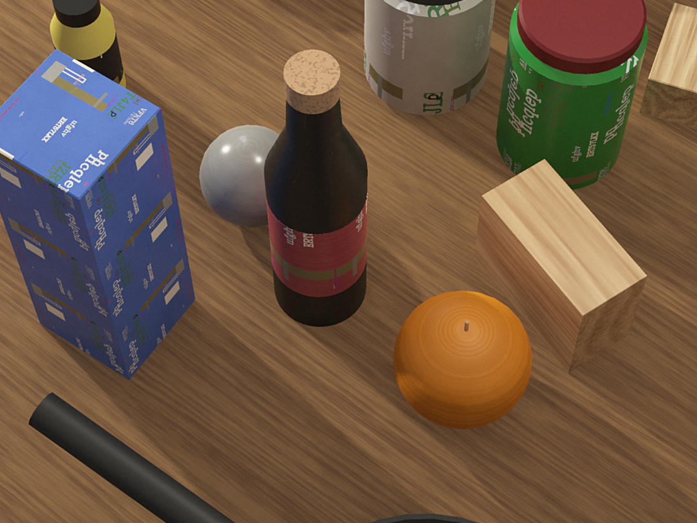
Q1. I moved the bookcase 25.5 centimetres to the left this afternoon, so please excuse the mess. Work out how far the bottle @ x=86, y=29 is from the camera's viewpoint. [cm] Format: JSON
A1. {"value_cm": 105.7}

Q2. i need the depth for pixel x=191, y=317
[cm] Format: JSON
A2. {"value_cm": 104.1}

